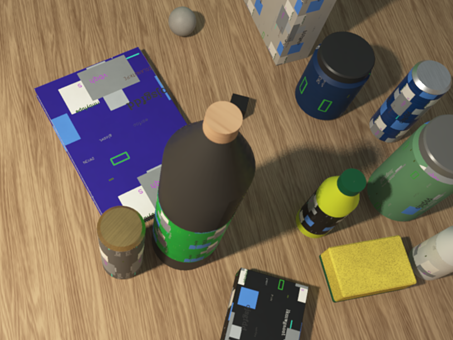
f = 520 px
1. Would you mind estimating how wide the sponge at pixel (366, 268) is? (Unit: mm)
71mm
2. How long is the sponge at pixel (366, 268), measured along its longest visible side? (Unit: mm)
109mm
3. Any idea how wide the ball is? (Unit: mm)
41mm
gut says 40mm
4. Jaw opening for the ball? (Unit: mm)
41mm
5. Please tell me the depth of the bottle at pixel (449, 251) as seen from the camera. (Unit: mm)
637mm
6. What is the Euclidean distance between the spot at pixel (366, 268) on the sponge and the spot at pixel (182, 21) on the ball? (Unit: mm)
446mm
